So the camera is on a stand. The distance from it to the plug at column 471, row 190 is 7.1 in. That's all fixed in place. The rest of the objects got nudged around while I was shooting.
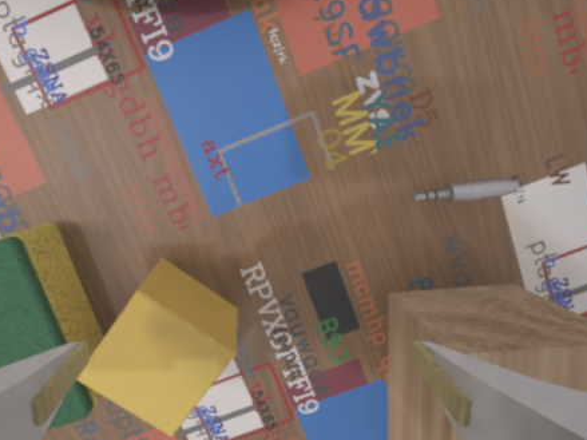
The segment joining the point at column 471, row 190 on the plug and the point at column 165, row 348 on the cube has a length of 5.9 in.
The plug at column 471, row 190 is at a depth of 7.1 in.
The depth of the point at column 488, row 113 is 7.3 in.
